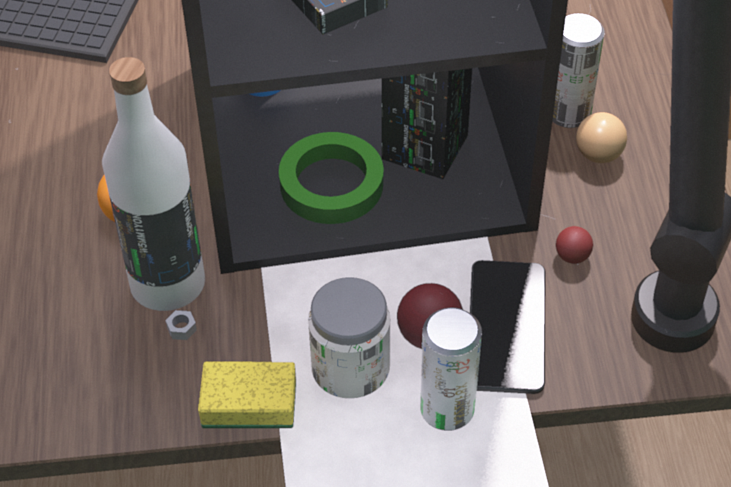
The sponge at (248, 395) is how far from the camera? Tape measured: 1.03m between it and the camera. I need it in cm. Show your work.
Distance: about 103.0 cm (given)
So the depth is 103.0 cm.
